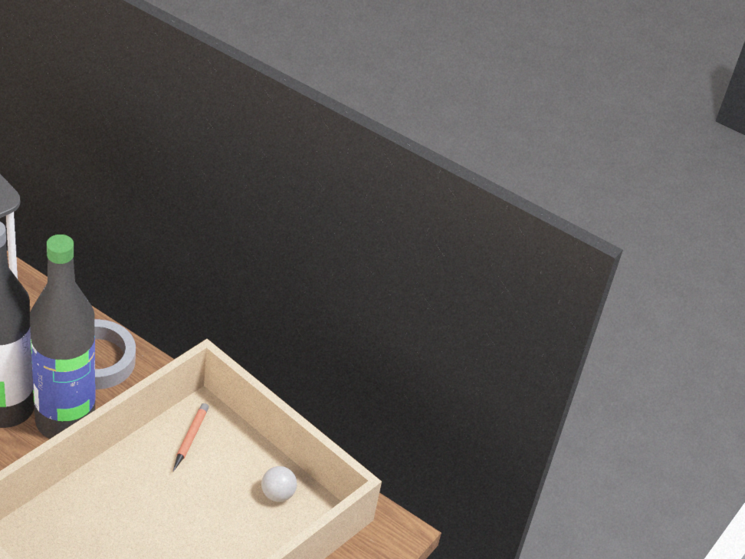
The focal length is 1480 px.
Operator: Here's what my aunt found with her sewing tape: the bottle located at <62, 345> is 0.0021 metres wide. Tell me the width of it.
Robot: Roughly 0.07 metres. The 0.0021 metres figure must have the wrong number or unit.
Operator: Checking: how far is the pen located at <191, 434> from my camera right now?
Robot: 1.84 metres
